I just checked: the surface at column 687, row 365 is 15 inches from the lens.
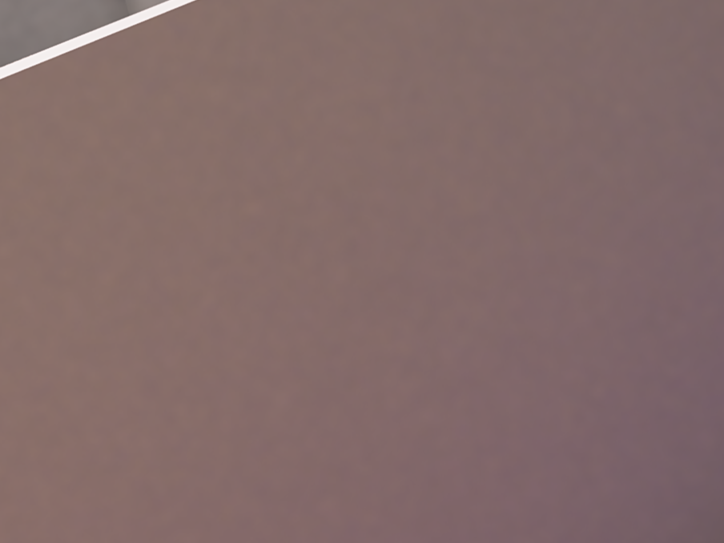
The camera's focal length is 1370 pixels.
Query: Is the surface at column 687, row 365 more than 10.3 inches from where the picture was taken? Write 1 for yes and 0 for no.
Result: 1
